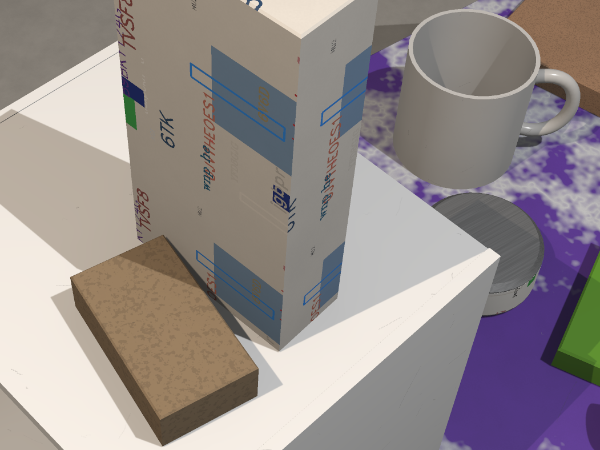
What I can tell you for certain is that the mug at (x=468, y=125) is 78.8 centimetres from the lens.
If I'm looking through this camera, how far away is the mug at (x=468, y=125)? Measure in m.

It's 0.788 m.

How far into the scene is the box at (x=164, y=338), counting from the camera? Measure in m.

0.466 m.

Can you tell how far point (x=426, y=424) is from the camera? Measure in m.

0.622 m.

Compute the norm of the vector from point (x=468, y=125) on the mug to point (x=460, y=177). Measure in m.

I get 0.055 m.

